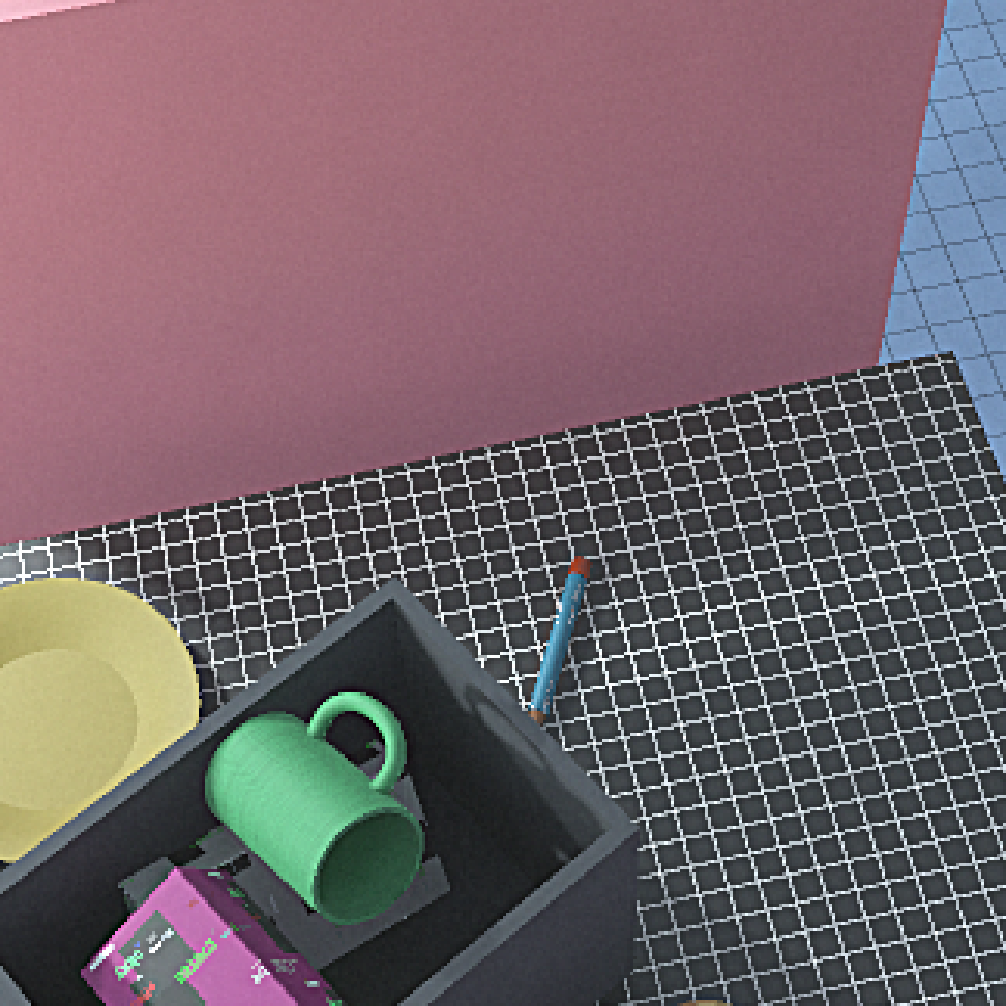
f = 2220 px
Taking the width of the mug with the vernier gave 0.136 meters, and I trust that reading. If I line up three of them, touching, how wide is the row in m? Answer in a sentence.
It works out to 0.408 meters.
